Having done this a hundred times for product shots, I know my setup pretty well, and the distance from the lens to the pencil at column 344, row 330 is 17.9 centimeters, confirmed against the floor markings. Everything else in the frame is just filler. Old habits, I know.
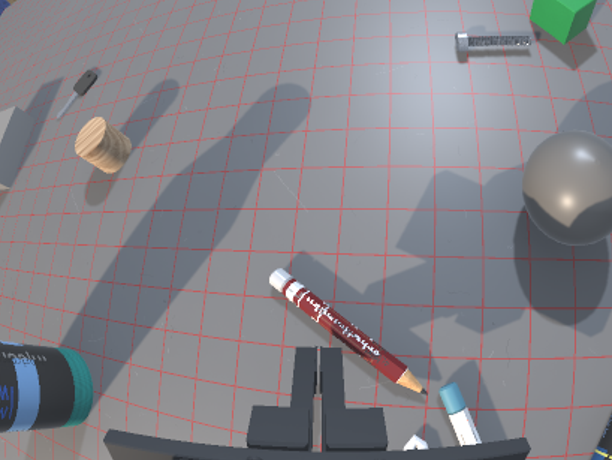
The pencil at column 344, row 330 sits 17.9 centimeters from the camera.
